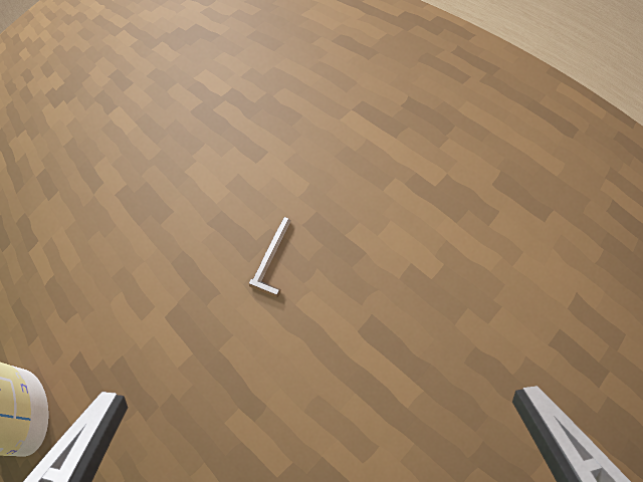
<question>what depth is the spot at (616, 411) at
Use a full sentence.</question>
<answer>The camera is separated from the spot at (616, 411) by 15.2 centimeters.</answer>
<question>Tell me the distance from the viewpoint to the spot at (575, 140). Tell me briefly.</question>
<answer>The camera depth at the spot at (575, 140) is 21.6 centimeters.</answer>
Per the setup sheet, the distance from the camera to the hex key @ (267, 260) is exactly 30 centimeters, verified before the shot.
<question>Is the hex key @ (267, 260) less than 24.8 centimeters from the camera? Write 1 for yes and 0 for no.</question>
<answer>0</answer>
